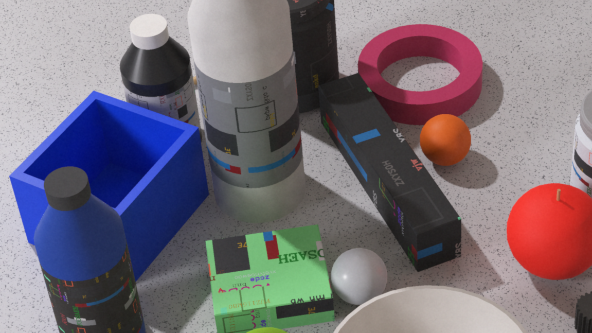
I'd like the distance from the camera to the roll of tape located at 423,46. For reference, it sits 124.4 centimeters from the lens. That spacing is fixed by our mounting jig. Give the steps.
Distance from the camera = 124.4 cm (as stated)
No estimate is needed, so the answer is 124.4 cm.
